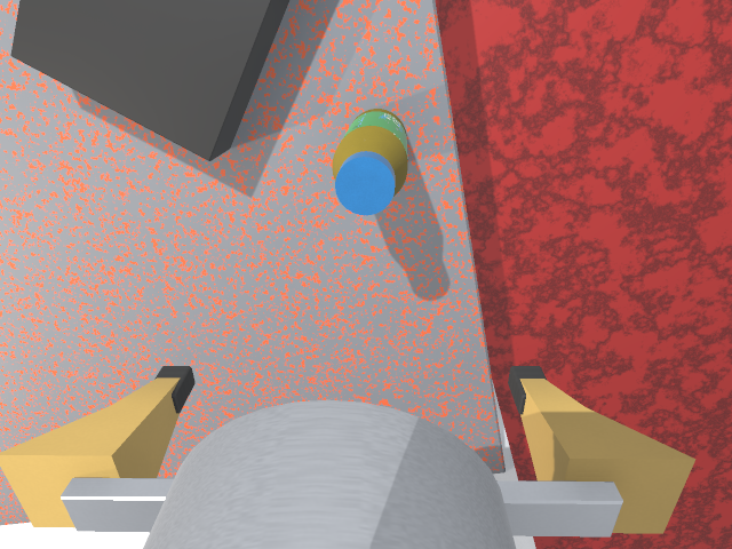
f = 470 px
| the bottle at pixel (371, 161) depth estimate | 23.1 centimetres |
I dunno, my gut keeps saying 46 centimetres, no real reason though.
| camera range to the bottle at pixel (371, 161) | 23.1 centimetres |
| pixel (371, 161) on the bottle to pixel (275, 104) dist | 14.7 centimetres |
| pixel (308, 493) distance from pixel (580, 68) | 101.6 centimetres |
